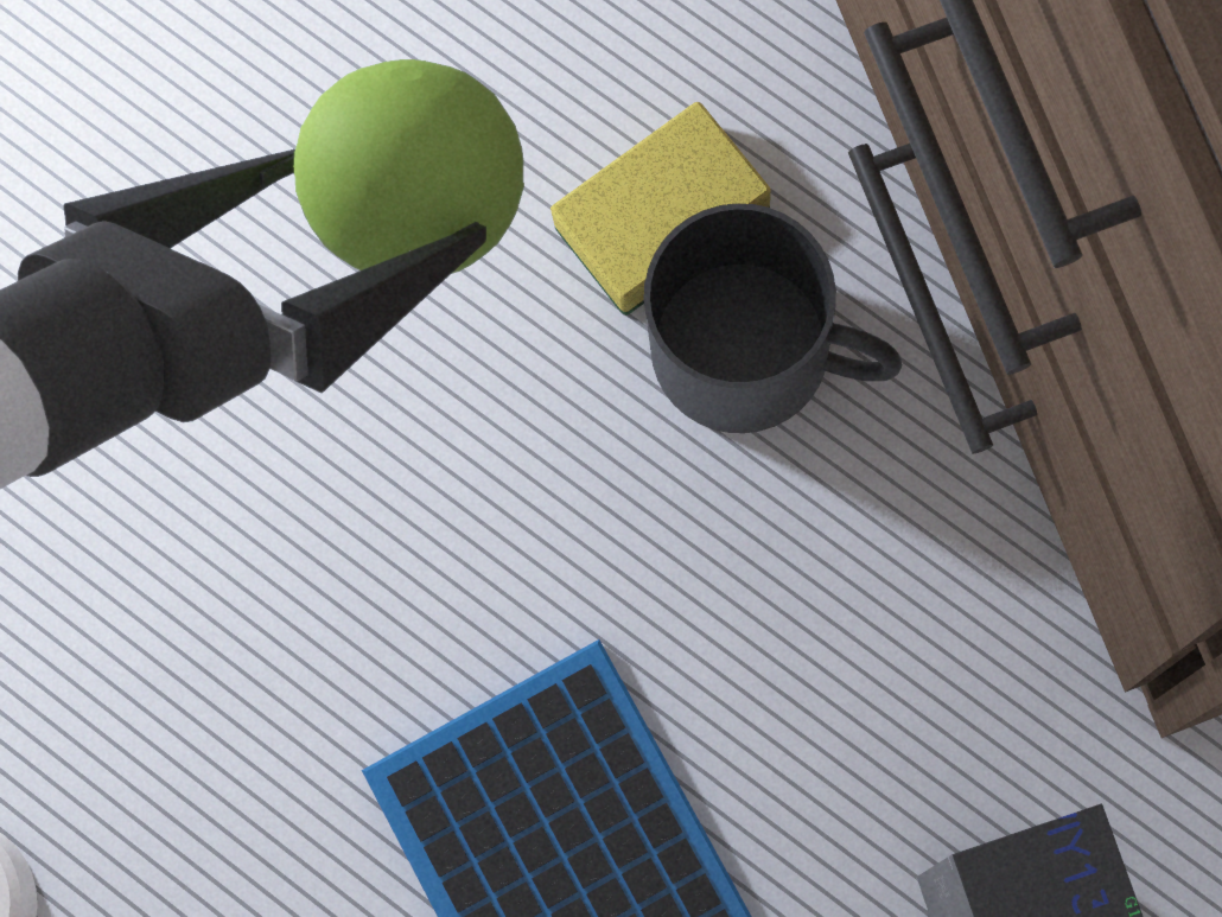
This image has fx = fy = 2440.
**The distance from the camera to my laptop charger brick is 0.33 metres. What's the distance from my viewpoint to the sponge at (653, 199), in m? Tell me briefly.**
The sponge at (653, 199) sits about 1.22 metres away.

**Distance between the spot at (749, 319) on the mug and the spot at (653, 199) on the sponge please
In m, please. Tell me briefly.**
About 0.08 metres, straight-line.

